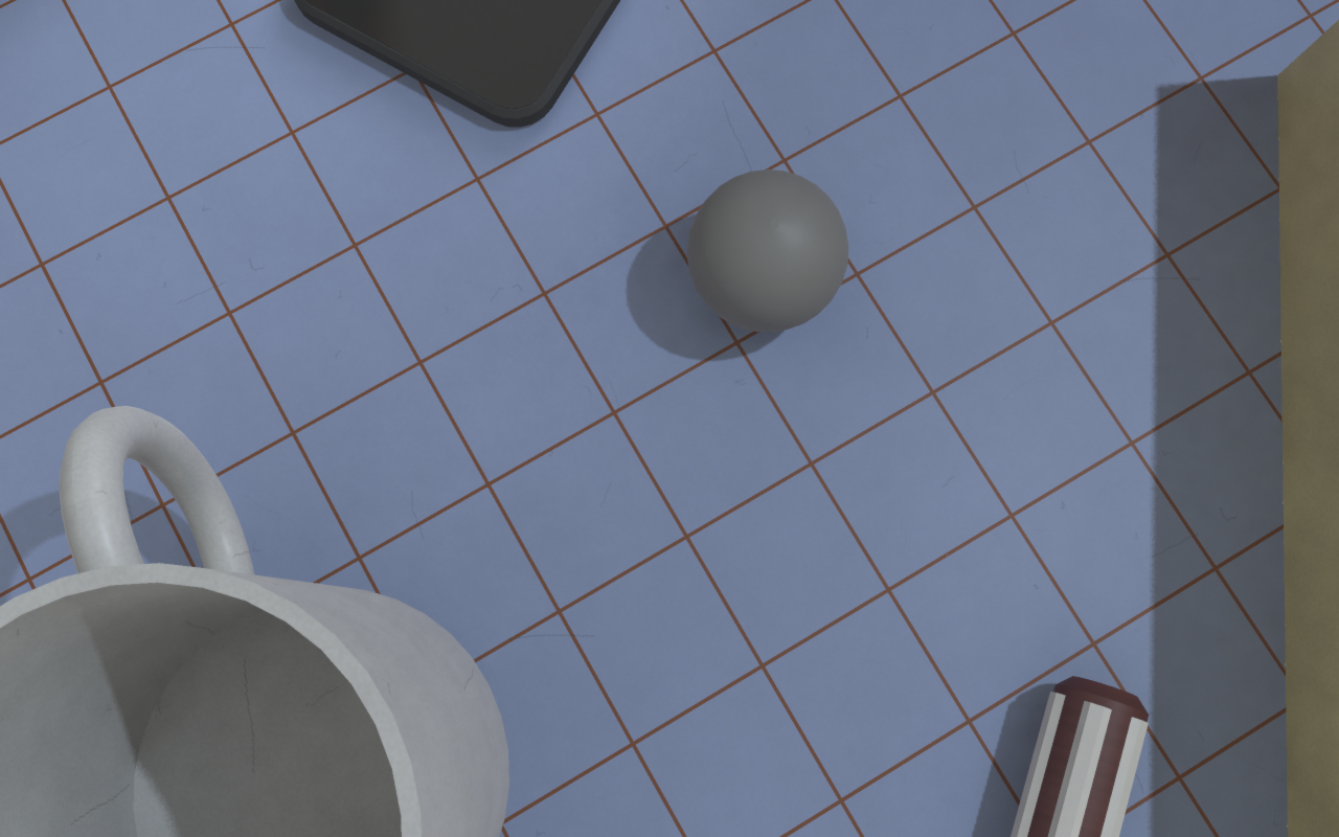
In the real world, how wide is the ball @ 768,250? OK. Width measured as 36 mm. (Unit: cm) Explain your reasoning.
Physical size = 3.6 cm (your figure)
No estimate is needed, so the answer is 3.6 cm.
